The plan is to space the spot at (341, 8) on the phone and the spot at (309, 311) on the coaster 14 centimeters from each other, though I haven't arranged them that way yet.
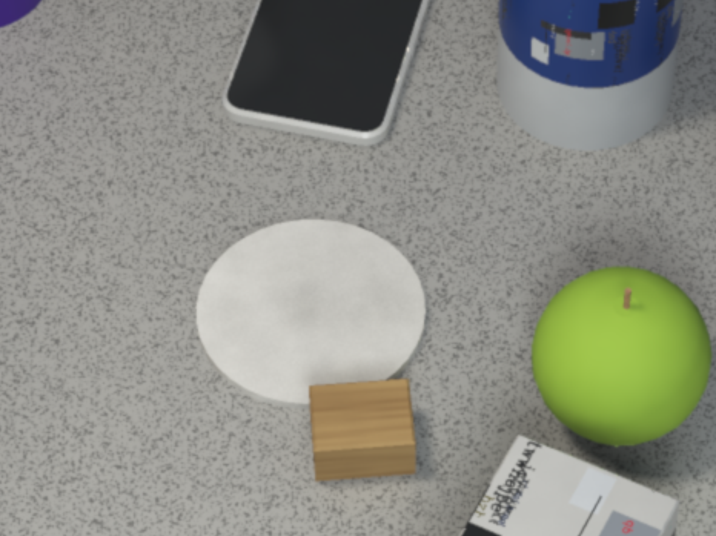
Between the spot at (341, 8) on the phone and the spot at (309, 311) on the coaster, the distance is 16 centimeters.
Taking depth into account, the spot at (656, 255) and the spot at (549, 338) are 10.5 centimeters apart.
